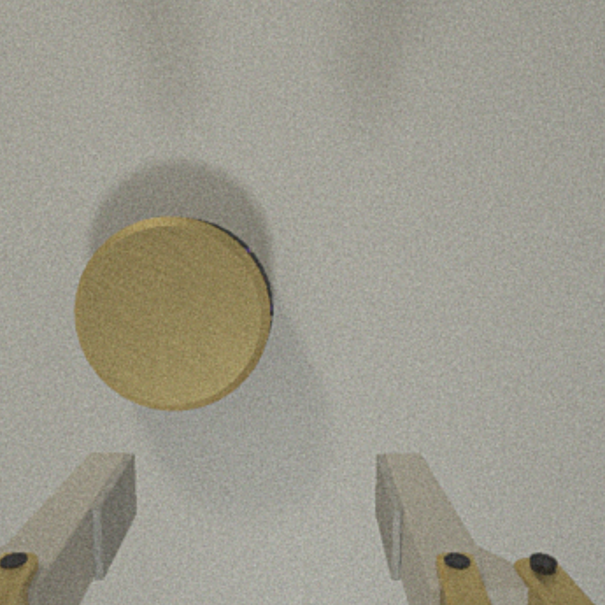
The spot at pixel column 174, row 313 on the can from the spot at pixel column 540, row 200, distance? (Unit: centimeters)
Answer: 17.8
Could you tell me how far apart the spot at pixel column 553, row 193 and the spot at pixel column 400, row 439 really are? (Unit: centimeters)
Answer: 13.8
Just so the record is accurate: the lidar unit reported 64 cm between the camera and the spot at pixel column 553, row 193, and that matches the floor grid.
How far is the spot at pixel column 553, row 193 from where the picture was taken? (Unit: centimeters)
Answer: 64
